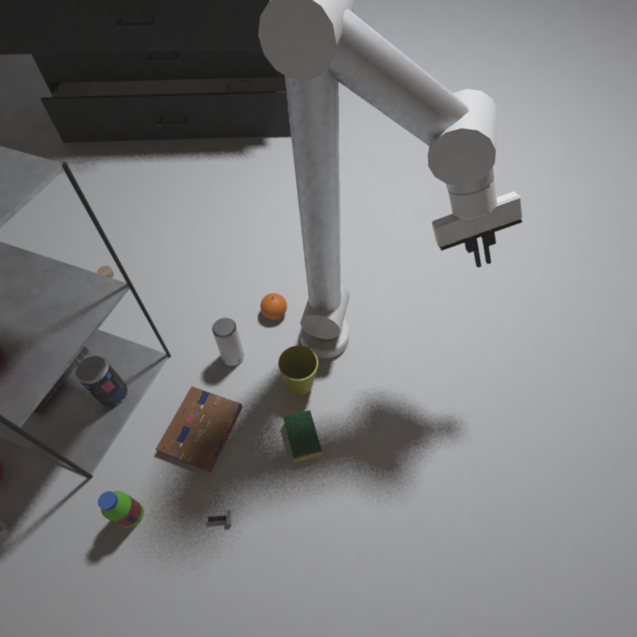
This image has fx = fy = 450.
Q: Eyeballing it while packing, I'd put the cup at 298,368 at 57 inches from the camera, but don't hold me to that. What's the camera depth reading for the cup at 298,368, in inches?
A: 40.9
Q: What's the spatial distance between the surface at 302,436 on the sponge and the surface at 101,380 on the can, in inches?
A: 16.8
